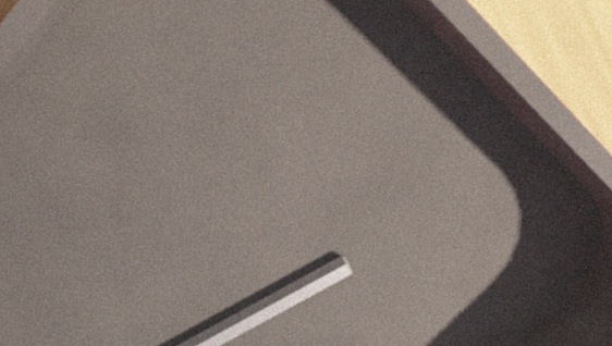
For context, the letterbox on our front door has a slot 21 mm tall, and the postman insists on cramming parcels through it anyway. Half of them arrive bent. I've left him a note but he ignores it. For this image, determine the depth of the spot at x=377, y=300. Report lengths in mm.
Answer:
Maybe 195 mm.
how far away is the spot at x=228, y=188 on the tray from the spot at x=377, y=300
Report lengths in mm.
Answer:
It comes to 56 mm.
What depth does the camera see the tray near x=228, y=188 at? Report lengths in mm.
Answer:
Estimated at 180 mm.
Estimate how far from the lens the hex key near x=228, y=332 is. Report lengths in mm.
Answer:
That's 187 mm.
